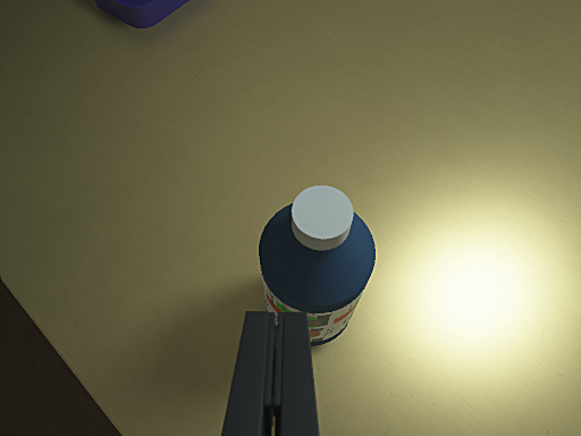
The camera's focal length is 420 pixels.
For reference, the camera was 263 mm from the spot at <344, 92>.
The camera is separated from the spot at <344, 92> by 263 mm.
